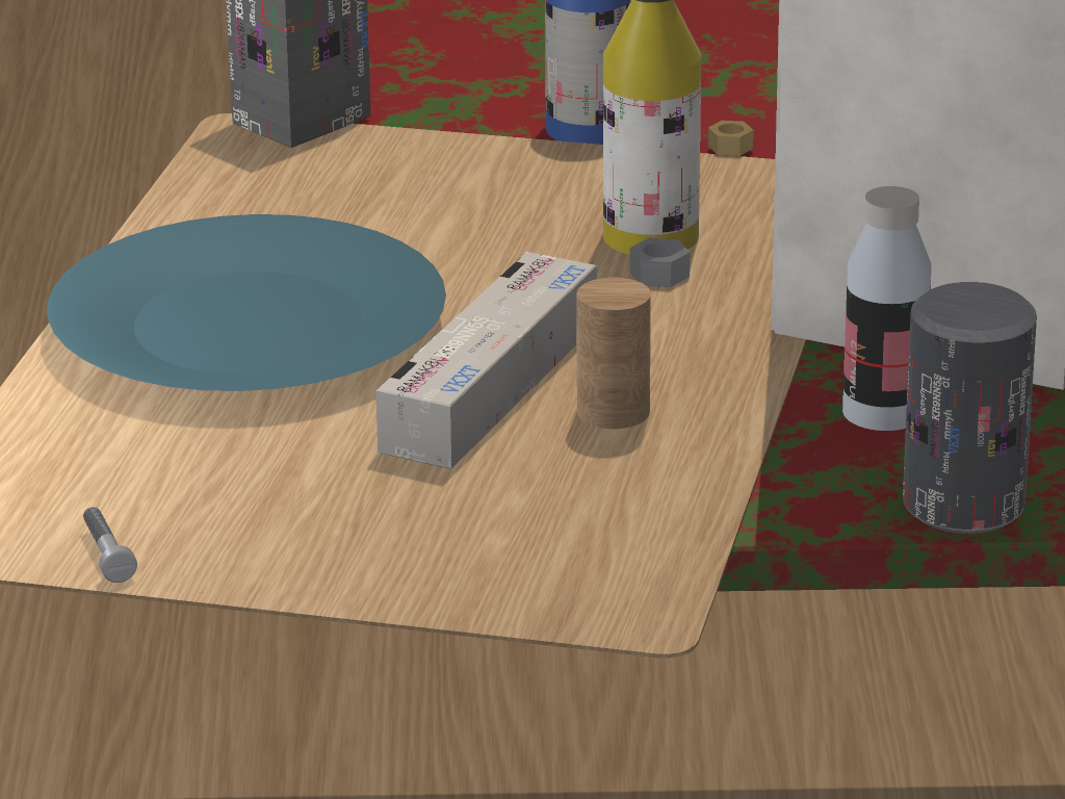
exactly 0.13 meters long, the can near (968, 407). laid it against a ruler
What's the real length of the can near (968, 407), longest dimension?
0.13 meters

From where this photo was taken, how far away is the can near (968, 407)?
1.9 meters

